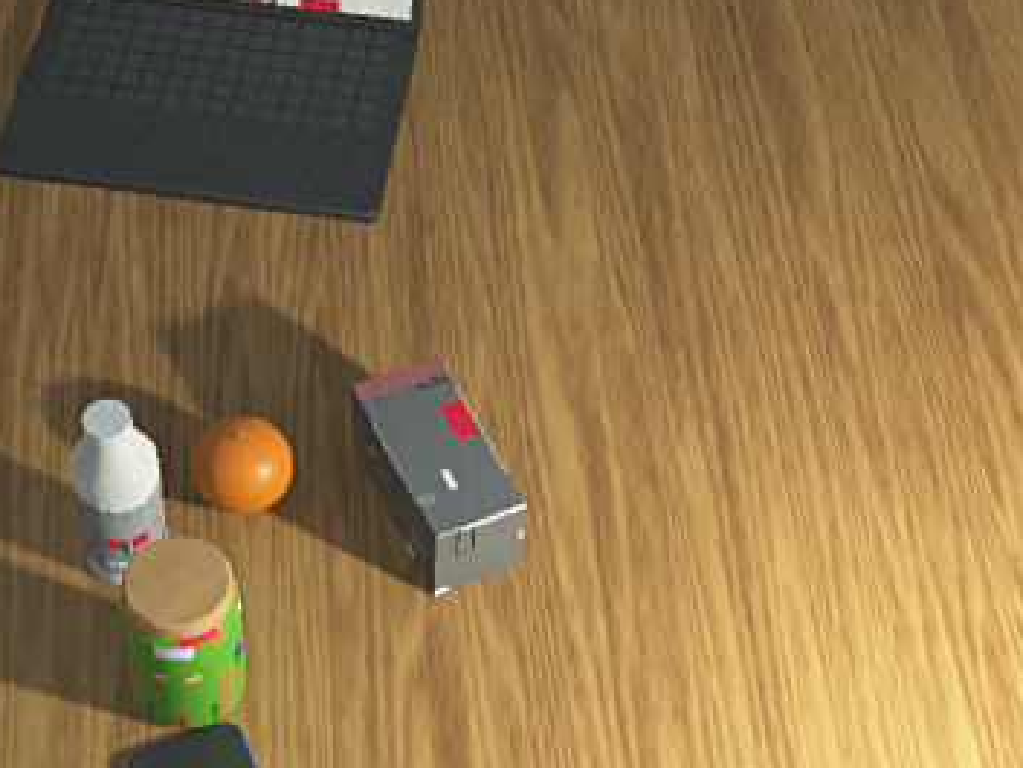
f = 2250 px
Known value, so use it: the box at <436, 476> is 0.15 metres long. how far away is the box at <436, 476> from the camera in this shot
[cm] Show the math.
Real size = 15.0 cm (your figure)
Edge pixels: (384, 376), (490, 571)
Size in pixels = √((490 - 384)² + (571 - 376)²) = 222 px
Distance = focal length · real size / size in pixels = 2250 · 15.0 / 222 = 152.0 cm
